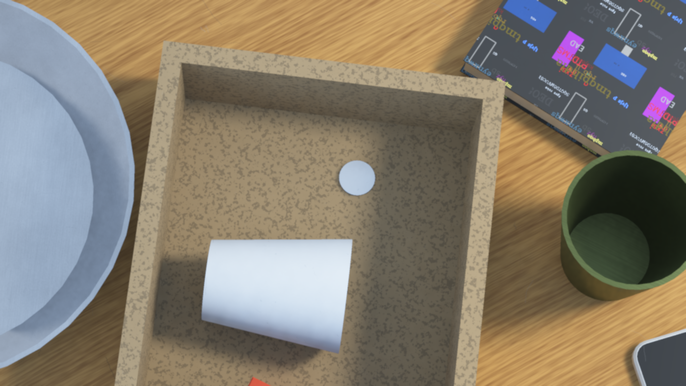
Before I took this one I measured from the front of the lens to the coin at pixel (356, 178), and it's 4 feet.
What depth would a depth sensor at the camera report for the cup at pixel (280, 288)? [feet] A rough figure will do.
4 feet from the camera.

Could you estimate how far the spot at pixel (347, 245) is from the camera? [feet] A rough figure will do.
That's 4 feet.

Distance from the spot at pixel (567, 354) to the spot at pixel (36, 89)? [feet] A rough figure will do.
1 foot

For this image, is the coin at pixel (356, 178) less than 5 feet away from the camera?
yes

